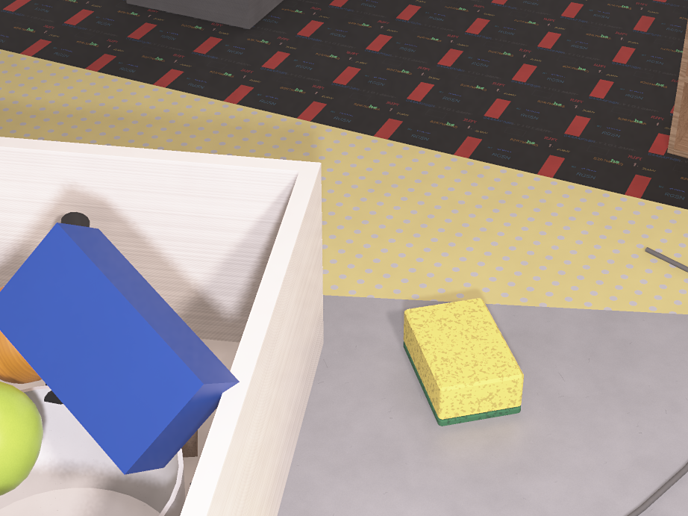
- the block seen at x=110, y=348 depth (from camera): 0.799 m
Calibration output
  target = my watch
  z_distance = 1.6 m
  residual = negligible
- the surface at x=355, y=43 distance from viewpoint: 2.919 m
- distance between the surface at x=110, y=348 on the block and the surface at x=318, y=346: 0.315 m
